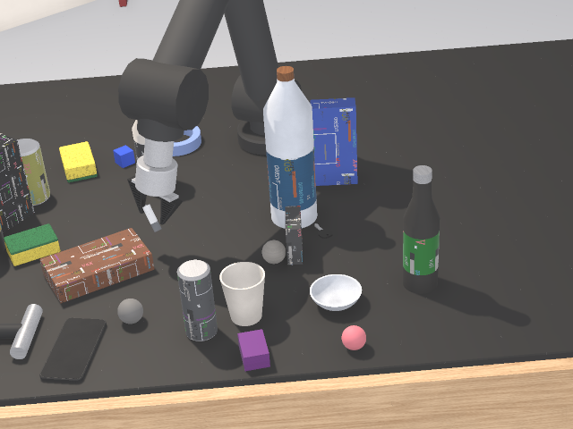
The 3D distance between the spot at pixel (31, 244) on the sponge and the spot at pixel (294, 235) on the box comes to 49 cm.
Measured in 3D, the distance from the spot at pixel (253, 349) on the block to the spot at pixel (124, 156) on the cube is 68 cm.
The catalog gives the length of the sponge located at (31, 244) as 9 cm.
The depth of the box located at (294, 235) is 179 cm.
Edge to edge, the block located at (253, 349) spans 4 cm.
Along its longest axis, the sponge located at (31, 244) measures 9 cm.
